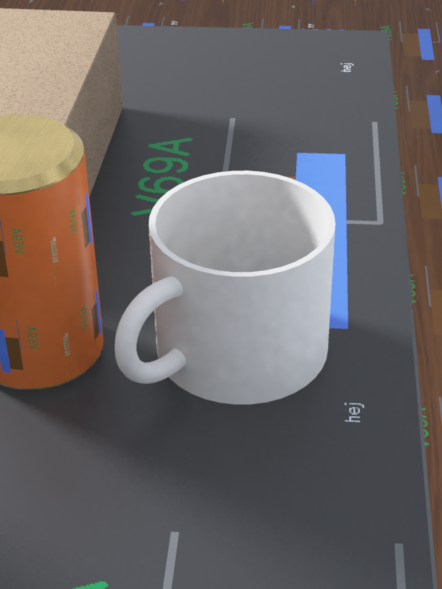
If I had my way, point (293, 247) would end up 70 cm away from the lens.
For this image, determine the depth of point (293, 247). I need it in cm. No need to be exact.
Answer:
59
